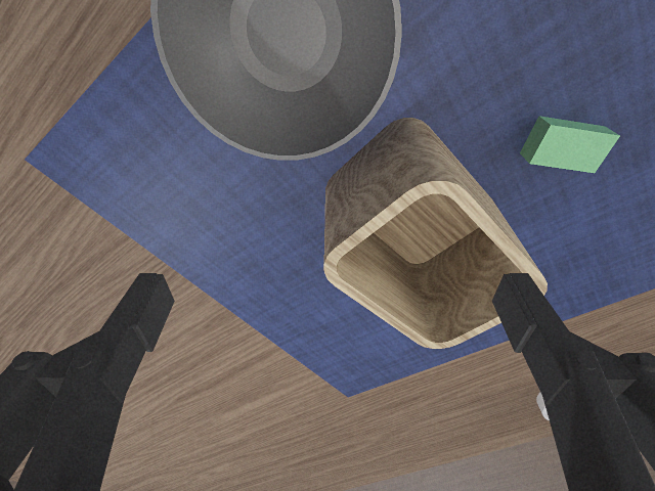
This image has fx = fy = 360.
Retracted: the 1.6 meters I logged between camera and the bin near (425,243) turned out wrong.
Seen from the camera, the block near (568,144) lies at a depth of 0.235 meters.
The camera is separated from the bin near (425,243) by 0.306 meters.
